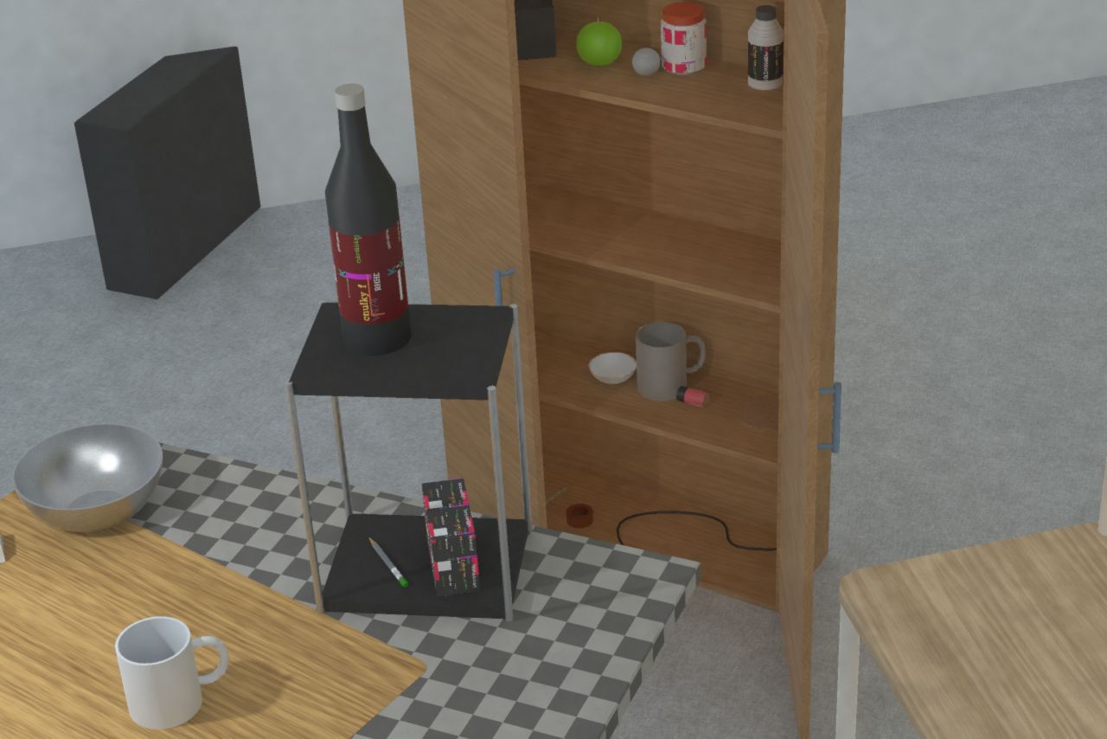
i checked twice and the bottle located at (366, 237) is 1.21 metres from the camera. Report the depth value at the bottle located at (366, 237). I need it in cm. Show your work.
Distance = 121.0 cm, as given
No estimate is needed, so the answer is 121.0 cm.
